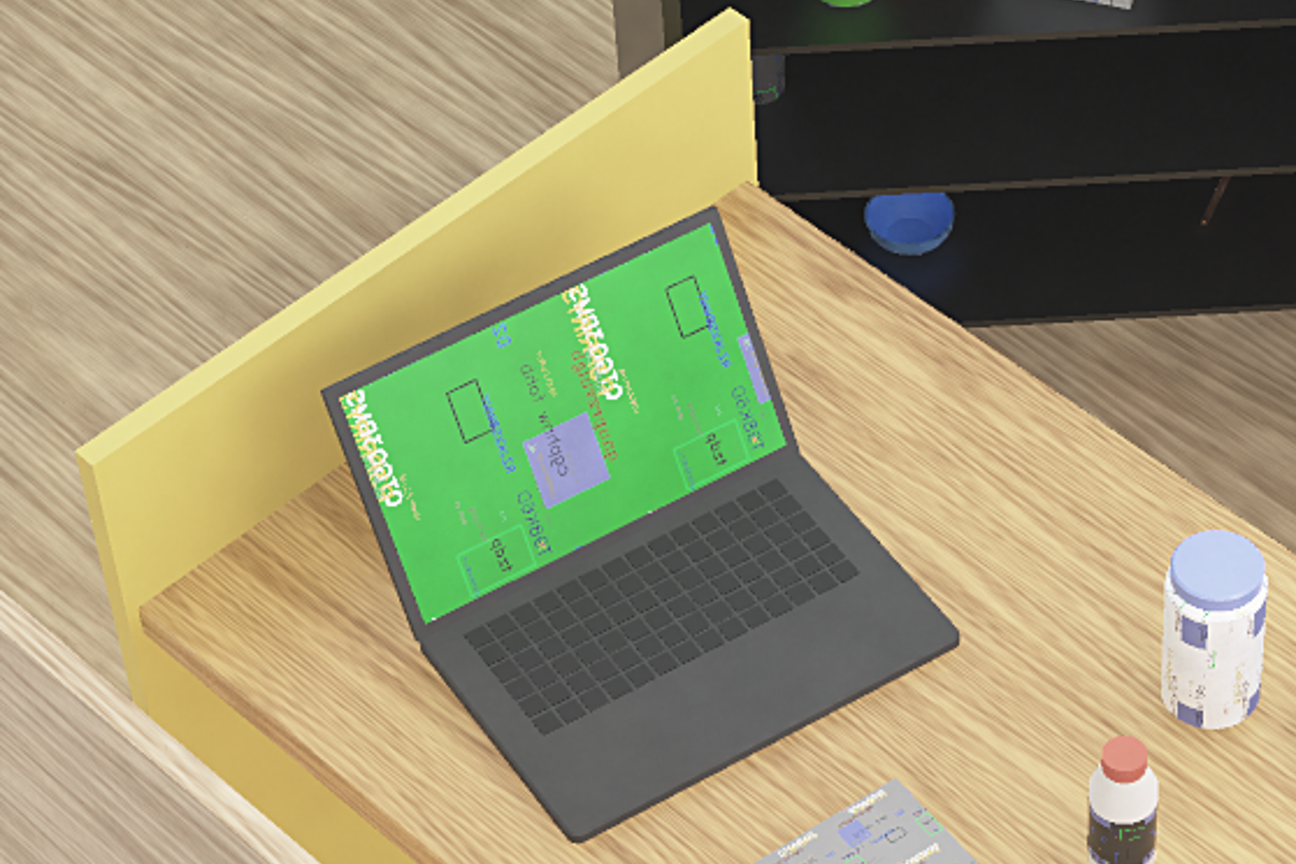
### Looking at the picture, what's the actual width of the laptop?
0.32 m or so.

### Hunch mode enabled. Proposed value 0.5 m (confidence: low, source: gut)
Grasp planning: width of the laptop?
roughly 0.32 m

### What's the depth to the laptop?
Approximately 3.13 m.

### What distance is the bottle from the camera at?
Depth: 2.87 m.

